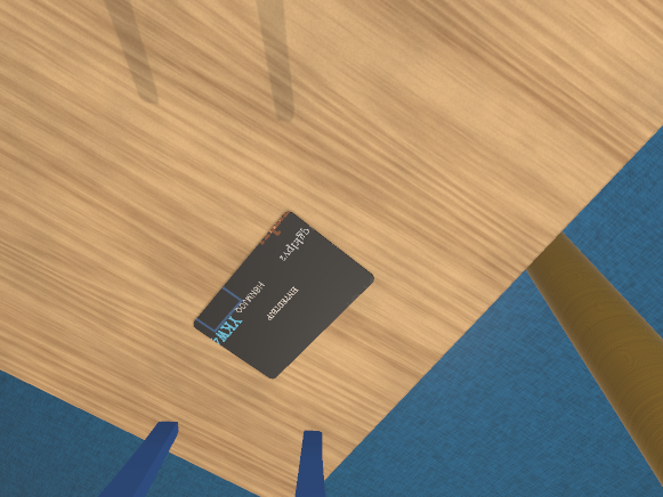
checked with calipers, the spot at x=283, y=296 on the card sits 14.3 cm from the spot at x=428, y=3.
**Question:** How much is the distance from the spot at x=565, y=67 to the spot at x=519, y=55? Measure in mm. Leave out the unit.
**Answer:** 18

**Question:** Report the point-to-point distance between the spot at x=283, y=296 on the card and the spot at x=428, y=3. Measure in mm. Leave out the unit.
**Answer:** 143

